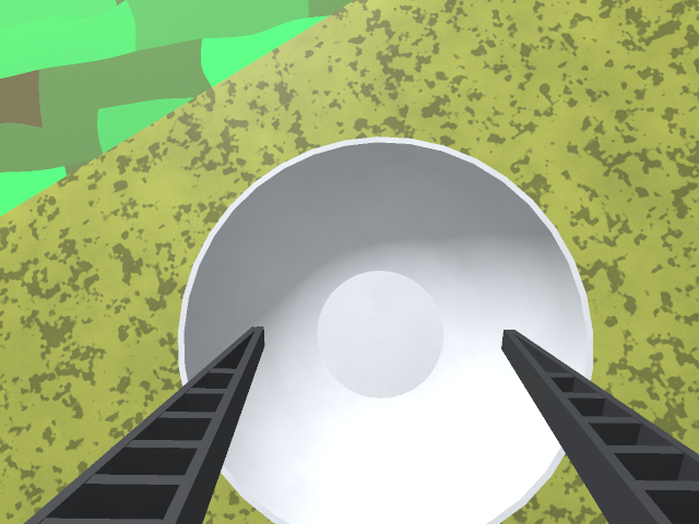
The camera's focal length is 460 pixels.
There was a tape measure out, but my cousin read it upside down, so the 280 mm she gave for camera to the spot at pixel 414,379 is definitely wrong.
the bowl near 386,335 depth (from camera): 289 mm
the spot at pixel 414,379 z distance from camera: 284 mm
